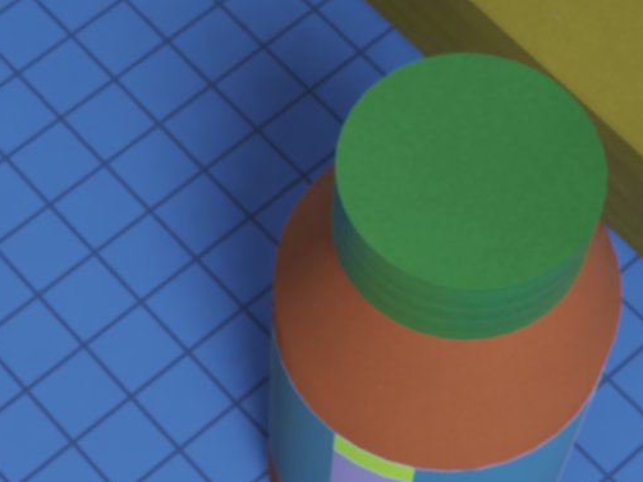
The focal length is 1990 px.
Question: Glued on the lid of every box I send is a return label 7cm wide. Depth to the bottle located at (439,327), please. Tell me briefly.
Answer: The camera sees the bottle located at (439,327) at a depth of 22.3cm.

